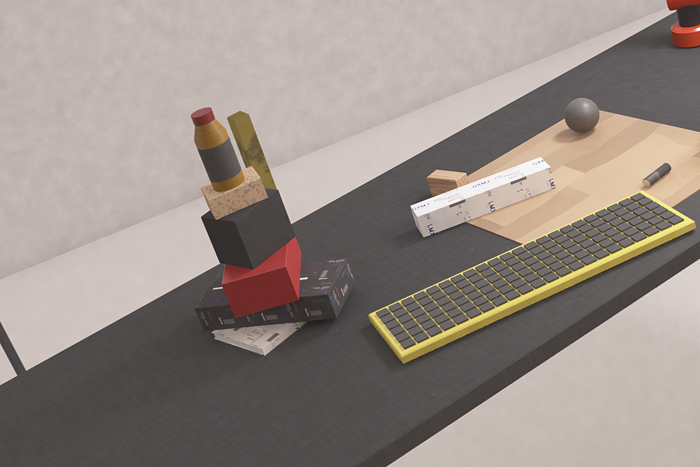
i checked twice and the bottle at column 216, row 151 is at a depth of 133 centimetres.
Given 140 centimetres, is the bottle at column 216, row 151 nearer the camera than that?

yes

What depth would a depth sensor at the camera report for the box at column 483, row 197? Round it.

~150 centimetres

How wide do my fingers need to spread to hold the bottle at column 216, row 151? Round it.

~4 centimetres

